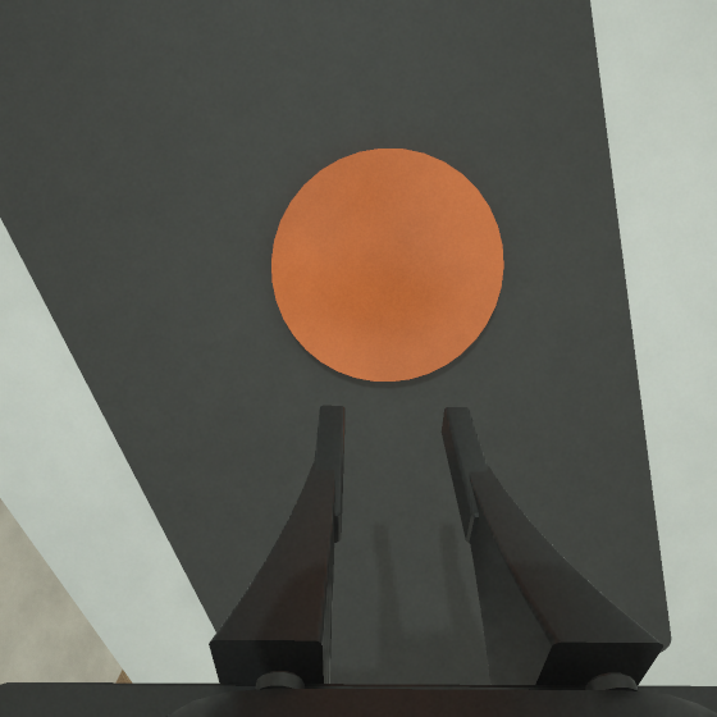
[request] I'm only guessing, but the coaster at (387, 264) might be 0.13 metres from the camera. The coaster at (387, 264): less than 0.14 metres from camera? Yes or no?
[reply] No.
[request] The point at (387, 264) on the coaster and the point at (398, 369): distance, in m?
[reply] 0.042 metres.
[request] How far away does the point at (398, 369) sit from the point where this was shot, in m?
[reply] 0.19 metres.
